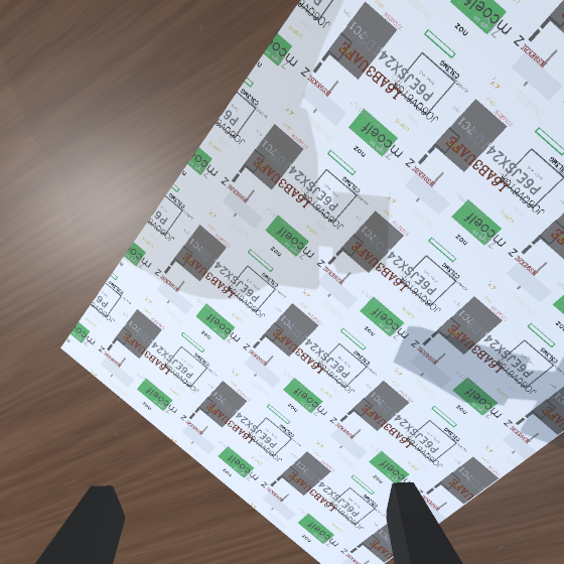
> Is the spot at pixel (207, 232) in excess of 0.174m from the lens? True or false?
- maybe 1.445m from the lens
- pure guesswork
true
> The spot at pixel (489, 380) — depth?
0.206m
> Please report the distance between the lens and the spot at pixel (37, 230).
0.231m
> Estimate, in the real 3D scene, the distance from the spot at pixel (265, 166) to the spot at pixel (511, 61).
0.104m
